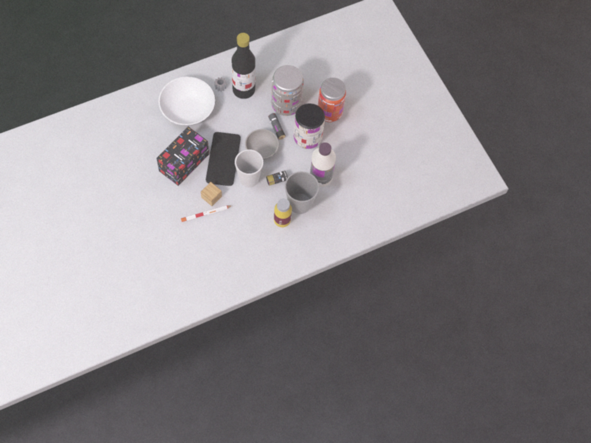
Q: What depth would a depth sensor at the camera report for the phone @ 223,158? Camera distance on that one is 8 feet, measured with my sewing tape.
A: 8 feet
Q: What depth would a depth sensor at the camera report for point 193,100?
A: 8.2 feet
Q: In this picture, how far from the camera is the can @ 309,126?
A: 7.8 feet
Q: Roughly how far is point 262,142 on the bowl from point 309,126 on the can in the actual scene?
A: 0.5 feet
